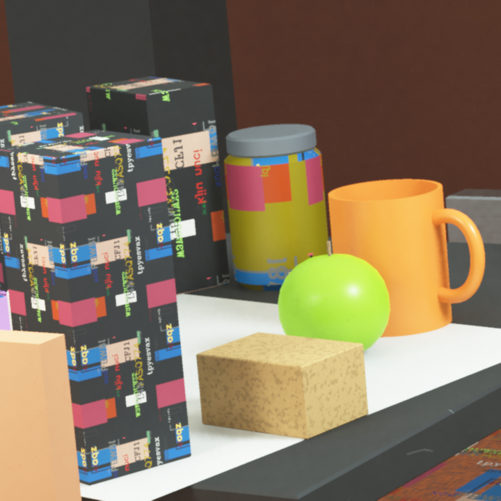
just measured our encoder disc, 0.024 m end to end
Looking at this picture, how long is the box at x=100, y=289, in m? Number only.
0.21
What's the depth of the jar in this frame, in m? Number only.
1.97
